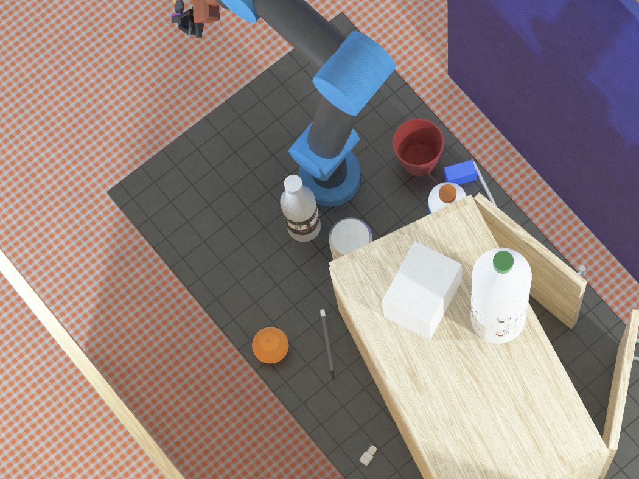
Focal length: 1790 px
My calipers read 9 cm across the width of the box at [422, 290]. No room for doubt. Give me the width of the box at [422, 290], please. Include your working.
True size ≈ 9.0 cm, as given
No estimate is needed, so the answer is 9.0 cm.
